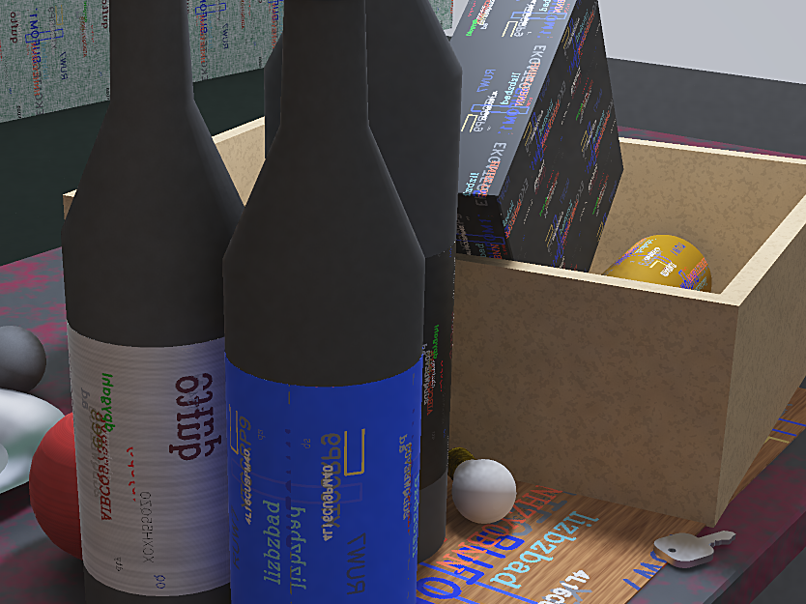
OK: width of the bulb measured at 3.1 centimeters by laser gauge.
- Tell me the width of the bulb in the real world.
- The physical width of the bulb comes out to 3.1 centimeters.
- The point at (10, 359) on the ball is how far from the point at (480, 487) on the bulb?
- The segment joining the point at (480, 487) on the bulb and the point at (10, 359) on the ball has a length of 30.4 centimeters.
